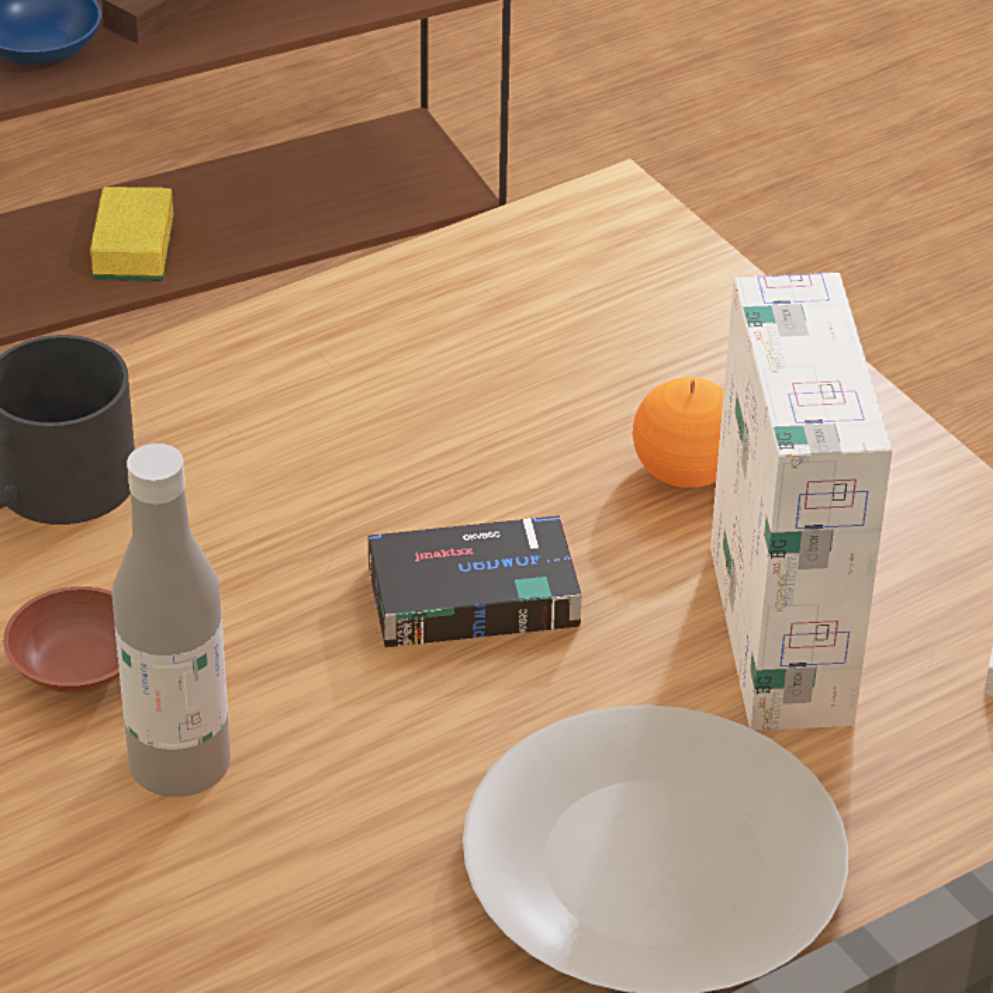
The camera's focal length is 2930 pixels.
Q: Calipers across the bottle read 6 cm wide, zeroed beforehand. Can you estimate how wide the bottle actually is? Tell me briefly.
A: It's 6 cm.
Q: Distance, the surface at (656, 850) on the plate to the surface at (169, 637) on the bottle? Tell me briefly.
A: Straight line: 31 cm.
